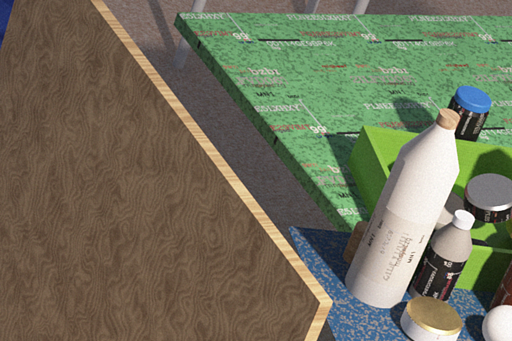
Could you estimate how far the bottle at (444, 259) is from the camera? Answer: About 2.83 m
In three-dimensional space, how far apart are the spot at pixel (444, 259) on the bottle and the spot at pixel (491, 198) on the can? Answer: About 0.24 m
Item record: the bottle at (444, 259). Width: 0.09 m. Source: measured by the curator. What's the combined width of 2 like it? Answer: 0.18 m
